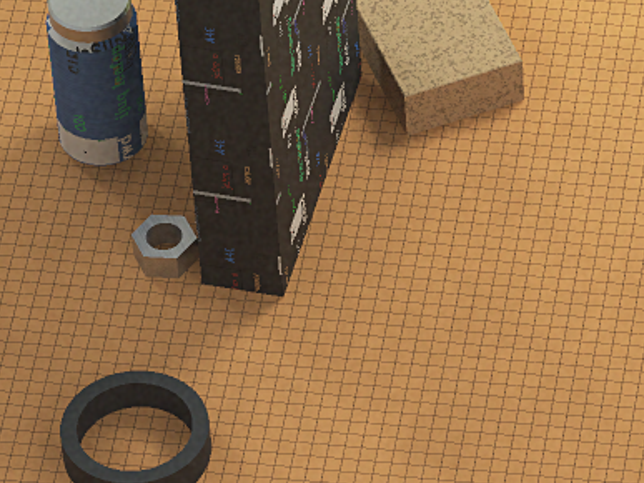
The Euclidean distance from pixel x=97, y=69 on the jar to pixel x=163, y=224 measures 11 cm.
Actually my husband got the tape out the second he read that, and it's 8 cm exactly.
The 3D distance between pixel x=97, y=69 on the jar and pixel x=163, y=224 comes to 8 cm.
